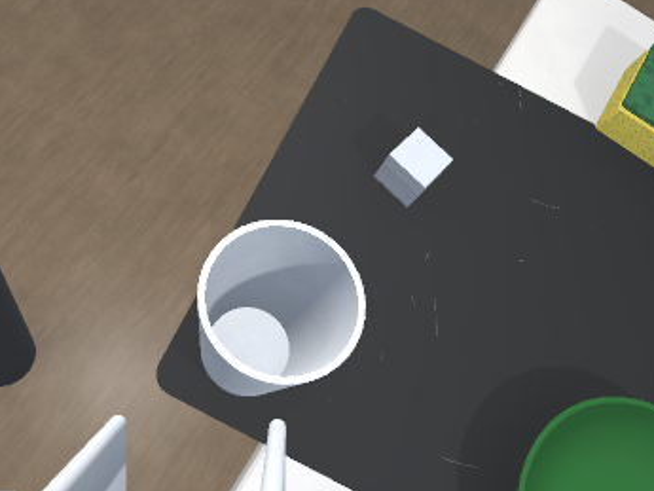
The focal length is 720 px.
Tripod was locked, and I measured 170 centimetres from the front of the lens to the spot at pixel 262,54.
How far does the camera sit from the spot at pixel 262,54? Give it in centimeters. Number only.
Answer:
170
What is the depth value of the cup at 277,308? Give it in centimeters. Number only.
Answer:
50.8
